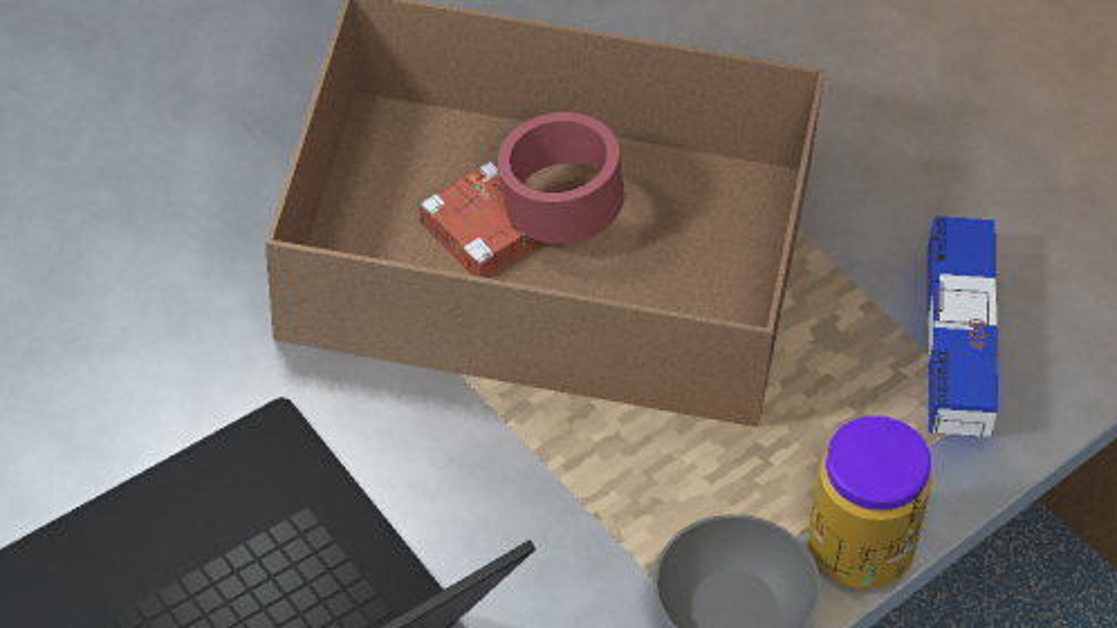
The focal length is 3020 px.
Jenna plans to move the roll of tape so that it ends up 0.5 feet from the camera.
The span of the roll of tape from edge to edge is 0.3 feet.
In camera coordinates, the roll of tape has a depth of 7.8 feet.
